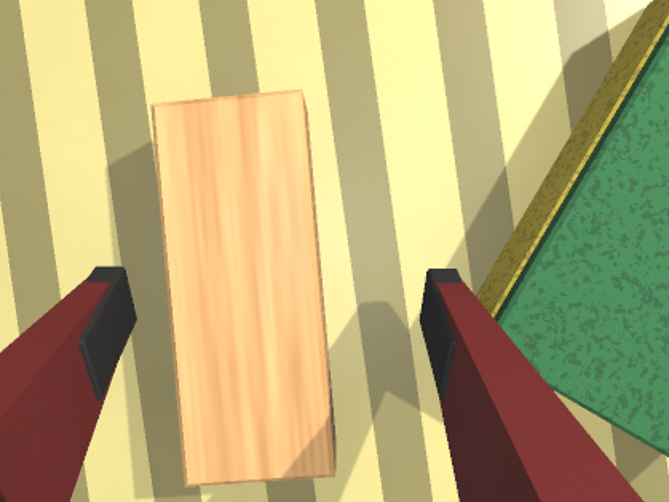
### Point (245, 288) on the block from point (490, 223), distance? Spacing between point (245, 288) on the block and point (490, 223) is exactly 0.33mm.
About 77mm, going by the photo. Is 0.33mm a typo?

